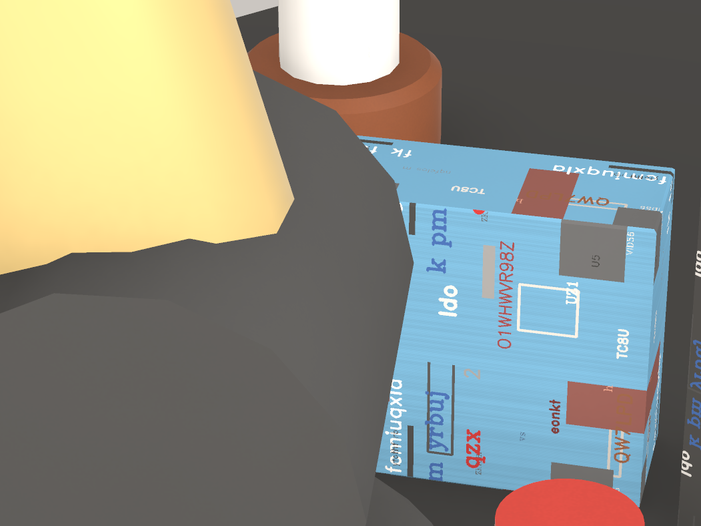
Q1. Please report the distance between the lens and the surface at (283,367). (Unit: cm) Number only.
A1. 51.8

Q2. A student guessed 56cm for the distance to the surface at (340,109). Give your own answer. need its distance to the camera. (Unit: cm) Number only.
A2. 86.5

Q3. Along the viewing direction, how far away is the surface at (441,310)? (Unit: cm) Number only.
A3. 69

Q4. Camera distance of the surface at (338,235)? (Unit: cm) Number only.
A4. 57.7

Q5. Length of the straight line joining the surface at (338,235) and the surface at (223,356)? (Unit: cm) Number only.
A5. 6.9

